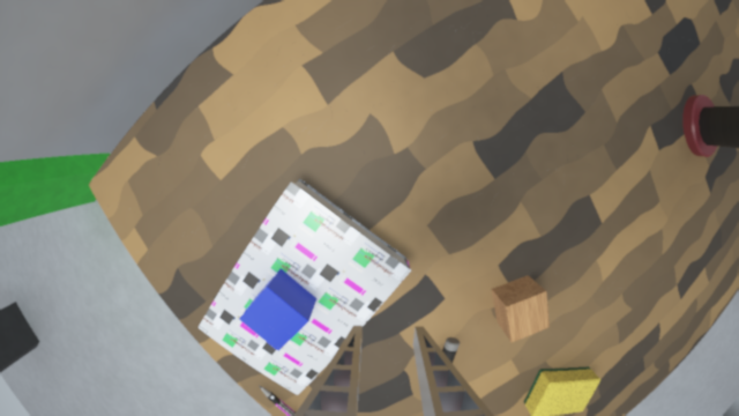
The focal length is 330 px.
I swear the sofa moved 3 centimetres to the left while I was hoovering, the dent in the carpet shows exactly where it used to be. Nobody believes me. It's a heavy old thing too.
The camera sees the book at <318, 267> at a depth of 29 centimetres.
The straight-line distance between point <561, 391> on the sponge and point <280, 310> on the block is 36 centimetres.
